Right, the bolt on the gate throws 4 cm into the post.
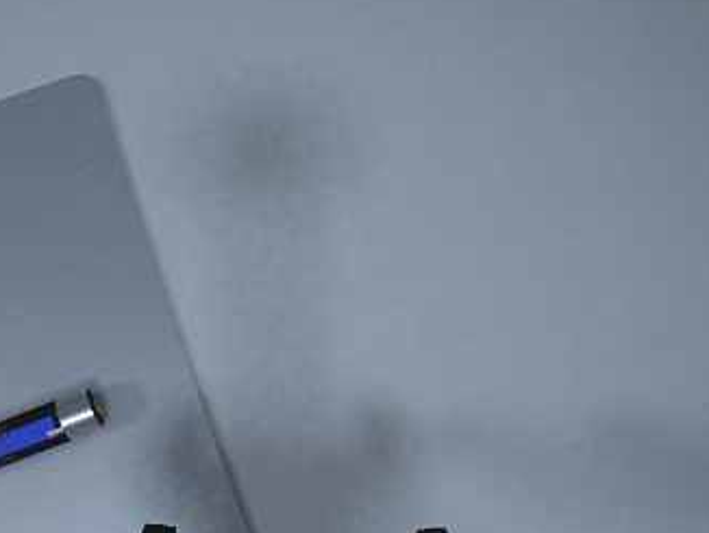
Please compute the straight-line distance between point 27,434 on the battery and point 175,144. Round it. Roughly 15 cm in a straight line.
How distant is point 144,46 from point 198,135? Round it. About 7 cm, straight-line.
